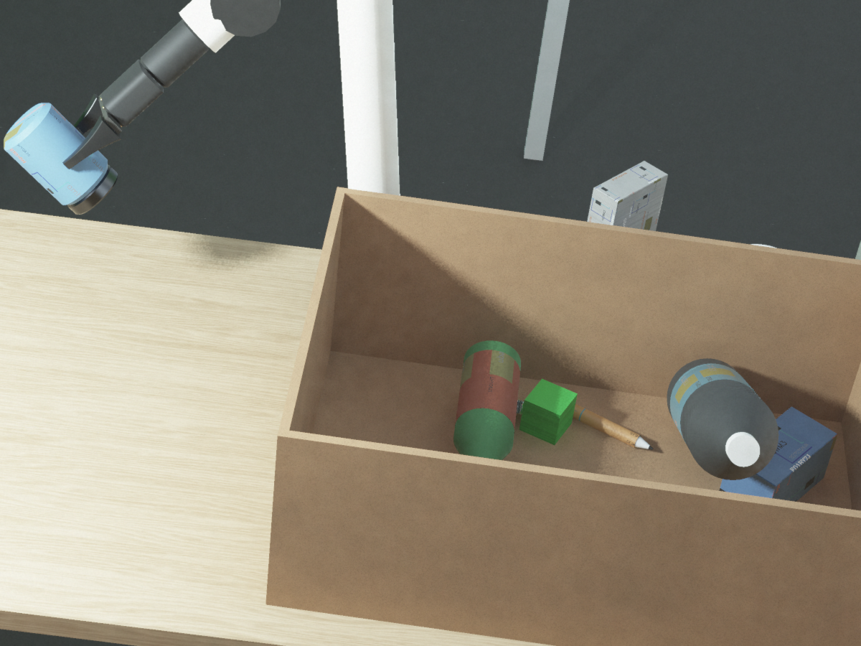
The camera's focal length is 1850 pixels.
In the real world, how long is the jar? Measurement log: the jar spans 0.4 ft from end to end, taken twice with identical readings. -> Along its longest axis, the jar measures 0.4 ft.
